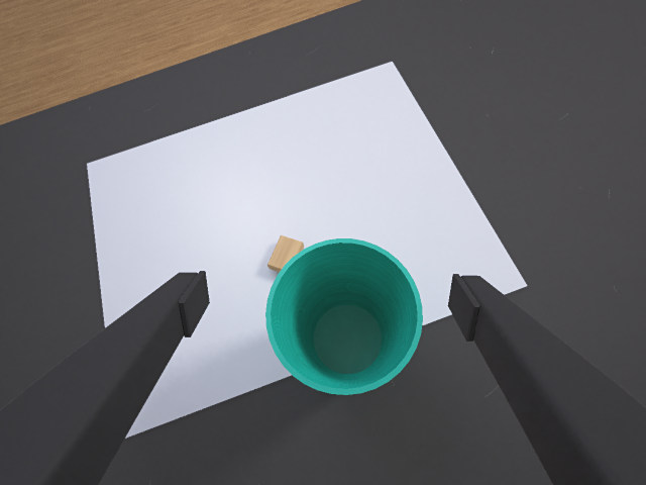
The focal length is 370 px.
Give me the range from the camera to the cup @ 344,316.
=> 0.323 metres
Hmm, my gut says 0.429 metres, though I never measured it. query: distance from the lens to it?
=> 0.323 metres
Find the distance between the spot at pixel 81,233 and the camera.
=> 0.384 metres
